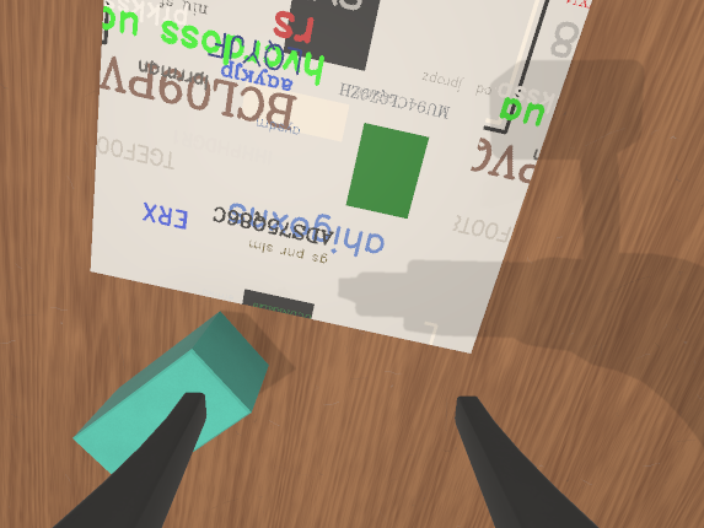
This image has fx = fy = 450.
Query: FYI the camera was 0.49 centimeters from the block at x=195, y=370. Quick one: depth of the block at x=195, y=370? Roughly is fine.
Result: I think there's been a mix-up: it looks like 20 centimeters, not 0.49 centimeters.
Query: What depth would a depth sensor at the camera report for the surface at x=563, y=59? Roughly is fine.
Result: 21 centimeters.
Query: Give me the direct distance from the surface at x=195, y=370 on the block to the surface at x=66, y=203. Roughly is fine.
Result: 11 centimeters.
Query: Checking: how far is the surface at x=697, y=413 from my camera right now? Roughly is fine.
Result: 26 centimeters.
